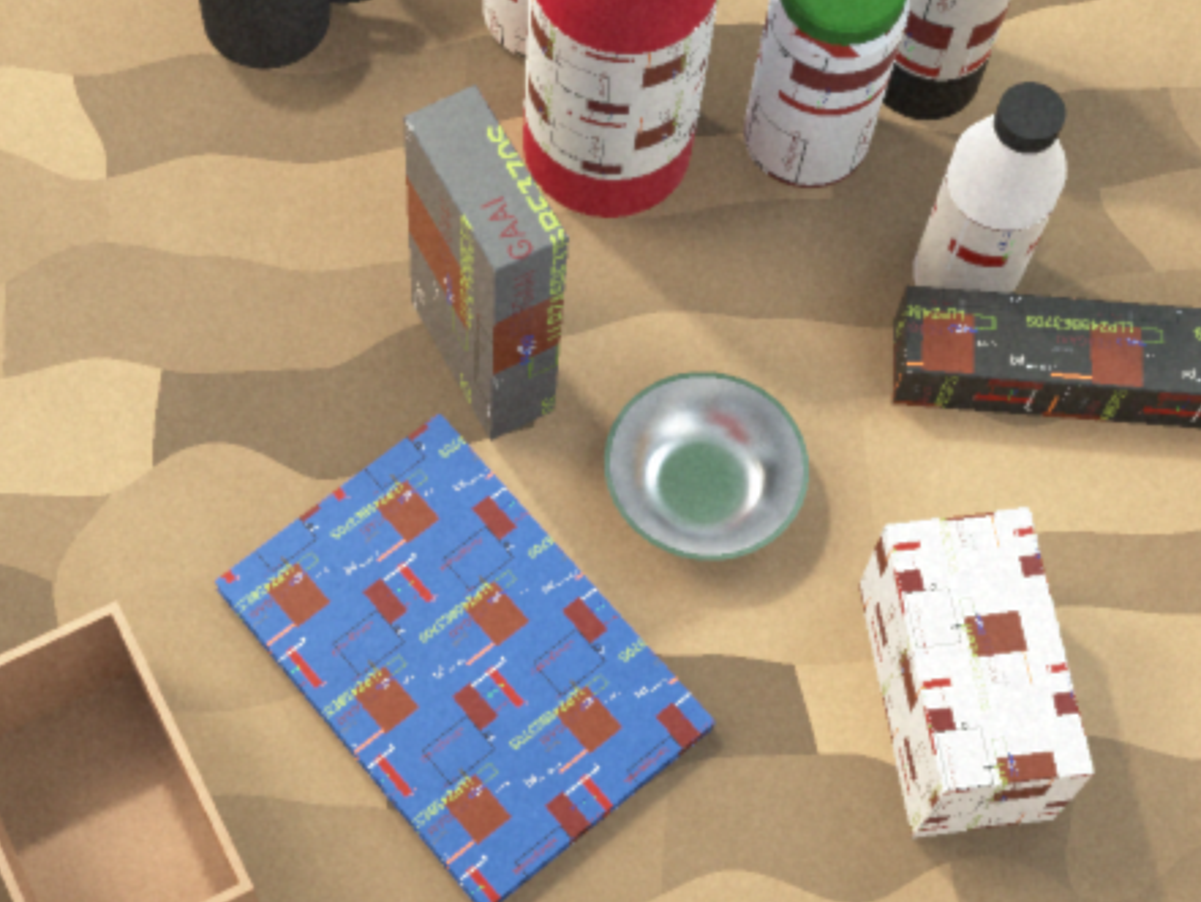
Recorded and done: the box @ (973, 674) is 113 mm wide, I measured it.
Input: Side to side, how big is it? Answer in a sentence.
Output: Width-wise, the box @ (973, 674) comes in at 113 mm.
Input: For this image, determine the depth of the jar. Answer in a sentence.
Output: Relative to the camera, the jar sits at a depth of 1468 mm.
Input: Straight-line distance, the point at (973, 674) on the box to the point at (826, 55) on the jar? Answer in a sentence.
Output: The Euclidean distance from the point at (973, 674) on the box to the point at (826, 55) on the jar measures 384 mm.
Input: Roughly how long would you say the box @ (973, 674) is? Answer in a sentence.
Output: The true length of the box @ (973, 674), not its pixel size, is 182 mm.
